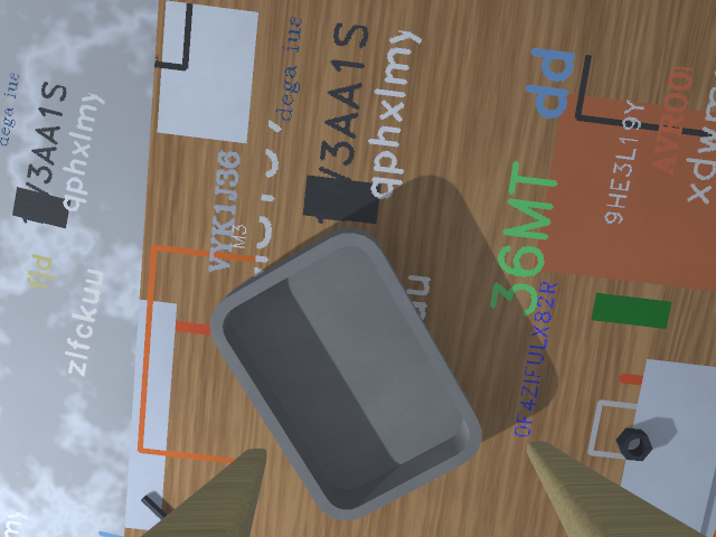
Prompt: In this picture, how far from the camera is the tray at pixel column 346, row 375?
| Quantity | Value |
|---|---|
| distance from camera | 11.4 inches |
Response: It's 11.4 inches away.

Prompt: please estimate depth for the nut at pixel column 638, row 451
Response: 11.7 inches.

